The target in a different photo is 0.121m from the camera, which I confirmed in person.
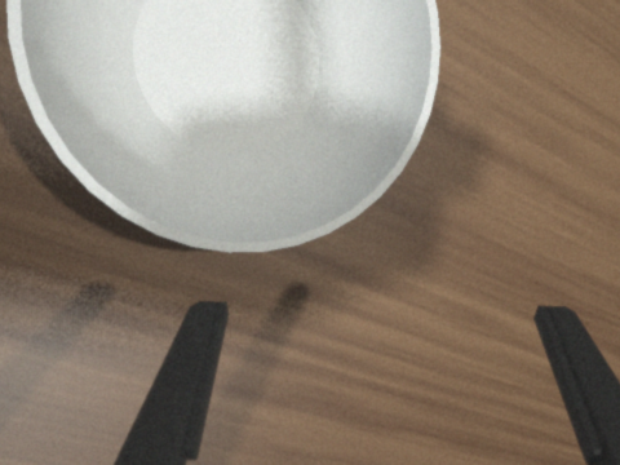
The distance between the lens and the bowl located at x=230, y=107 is 0.199m.
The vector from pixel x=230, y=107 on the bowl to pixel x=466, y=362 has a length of 0.156m.
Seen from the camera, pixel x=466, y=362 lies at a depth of 0.252m.
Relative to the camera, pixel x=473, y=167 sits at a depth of 0.236m.
